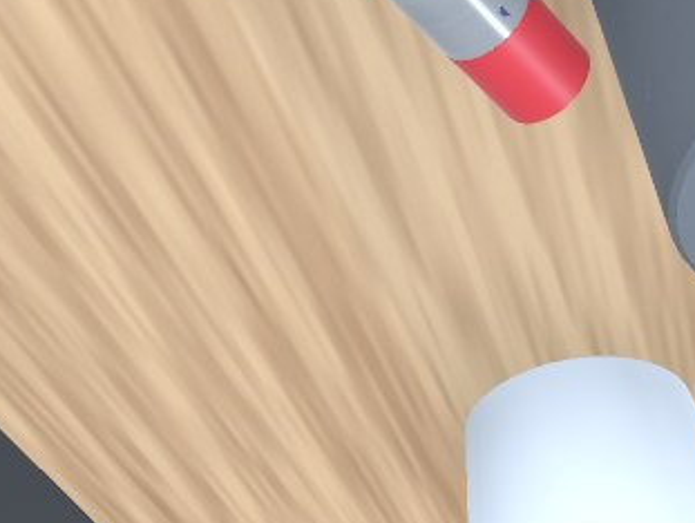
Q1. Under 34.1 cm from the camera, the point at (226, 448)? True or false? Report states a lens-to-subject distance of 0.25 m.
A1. True

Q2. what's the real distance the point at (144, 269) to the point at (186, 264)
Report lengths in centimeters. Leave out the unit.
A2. 0.8

